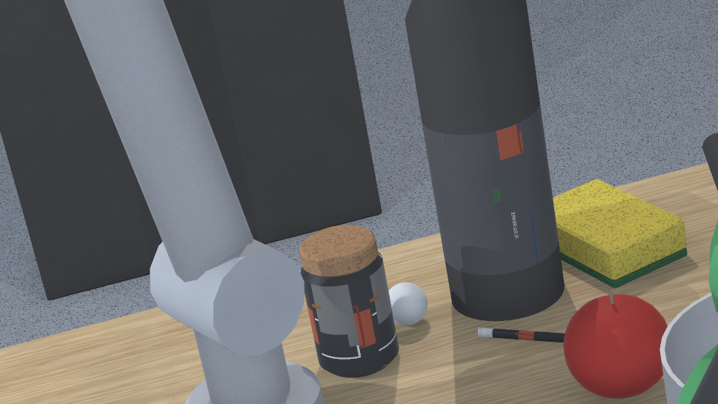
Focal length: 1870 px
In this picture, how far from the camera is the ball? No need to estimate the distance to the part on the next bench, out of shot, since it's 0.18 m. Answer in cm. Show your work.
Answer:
True span ≈ 2.8 cm
Opposite edges: (391, 306), (427, 300)
Span in the image = √((427 - 391)² + (306 - 300)²) = 36 px
Distance from the camera = focal length · true span / span in the image = 1870 · 2.8 / 36 = 145.4 cm
